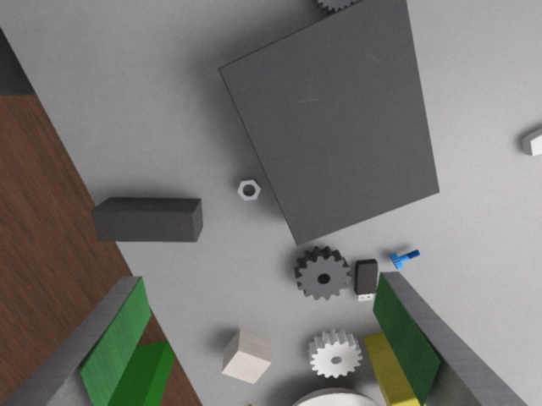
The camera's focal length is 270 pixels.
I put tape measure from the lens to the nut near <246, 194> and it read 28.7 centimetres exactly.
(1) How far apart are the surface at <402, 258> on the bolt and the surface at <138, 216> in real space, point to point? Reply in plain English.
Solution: I get 30 centimetres.
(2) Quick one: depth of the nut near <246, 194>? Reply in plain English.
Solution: It's 28.7 centimetres.
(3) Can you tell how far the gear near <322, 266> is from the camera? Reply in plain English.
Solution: The camera is 31 centimetres from the gear near <322, 266>.
